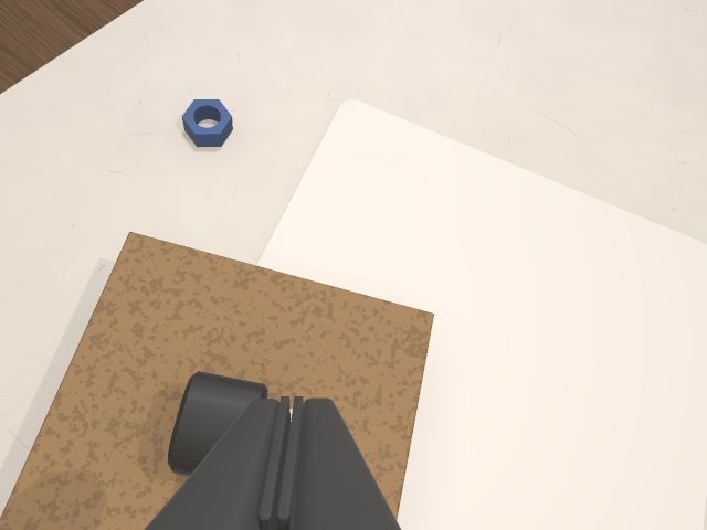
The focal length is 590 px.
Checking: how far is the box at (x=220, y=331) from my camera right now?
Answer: 0.265 m.
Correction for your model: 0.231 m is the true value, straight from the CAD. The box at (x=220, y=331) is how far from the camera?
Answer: 0.231 m.
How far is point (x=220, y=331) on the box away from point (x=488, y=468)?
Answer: 0.137 m.
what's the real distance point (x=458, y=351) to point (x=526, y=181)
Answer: 0.112 m.
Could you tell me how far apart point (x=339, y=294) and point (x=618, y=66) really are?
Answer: 0.27 m.
